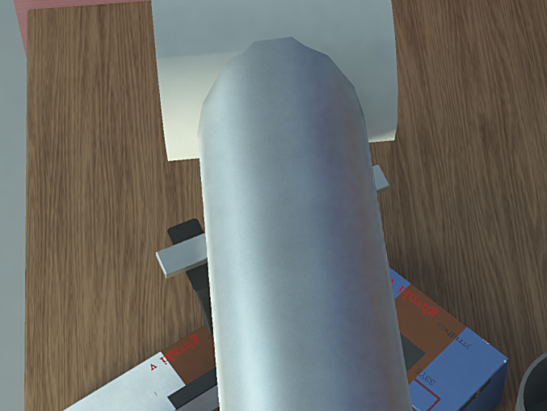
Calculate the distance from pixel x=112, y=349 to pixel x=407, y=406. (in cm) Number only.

71.2

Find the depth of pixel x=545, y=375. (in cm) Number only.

125.7

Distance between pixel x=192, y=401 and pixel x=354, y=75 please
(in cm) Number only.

57.5

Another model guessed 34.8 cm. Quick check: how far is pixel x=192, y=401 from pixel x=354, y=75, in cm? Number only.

57.5

